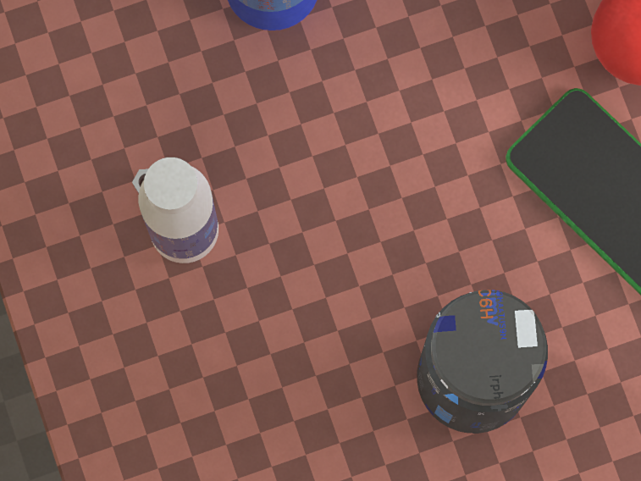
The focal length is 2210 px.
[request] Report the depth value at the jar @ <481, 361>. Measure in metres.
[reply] 1.21 metres
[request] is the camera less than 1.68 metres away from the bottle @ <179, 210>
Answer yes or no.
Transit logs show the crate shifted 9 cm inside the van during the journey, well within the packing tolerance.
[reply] Yes
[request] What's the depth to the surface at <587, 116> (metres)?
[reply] 1.37 metres
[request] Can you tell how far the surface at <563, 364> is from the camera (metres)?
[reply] 1.35 metres
